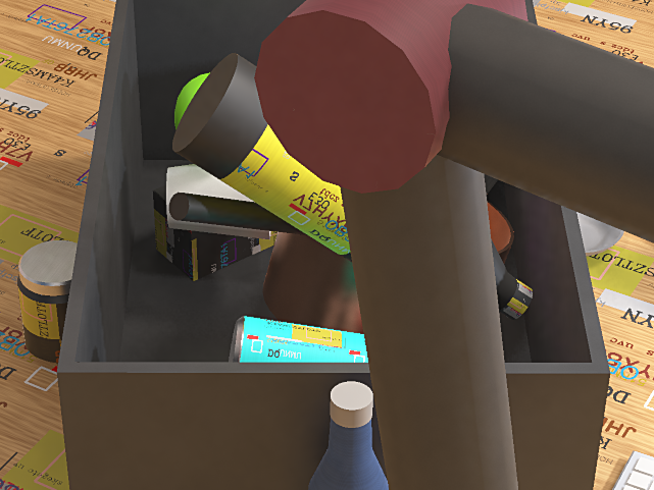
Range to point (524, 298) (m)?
1.433 m.
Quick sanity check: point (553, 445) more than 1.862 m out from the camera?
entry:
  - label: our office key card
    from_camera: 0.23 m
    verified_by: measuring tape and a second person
No.
